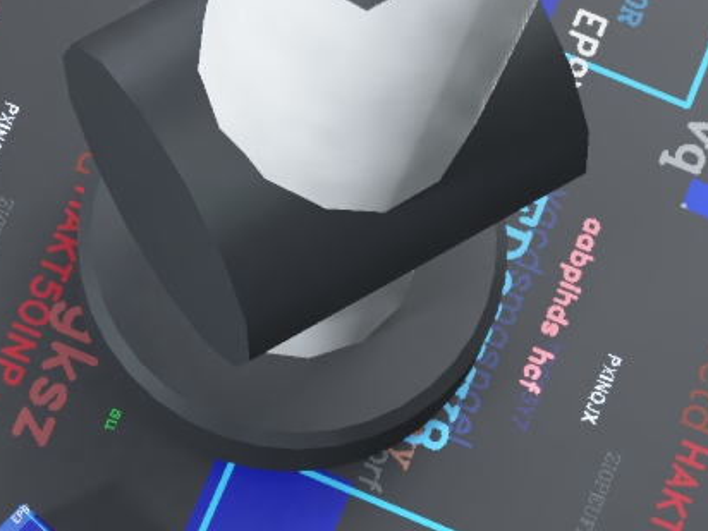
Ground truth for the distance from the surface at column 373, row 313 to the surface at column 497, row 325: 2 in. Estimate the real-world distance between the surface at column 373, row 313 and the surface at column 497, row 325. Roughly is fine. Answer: 2 in
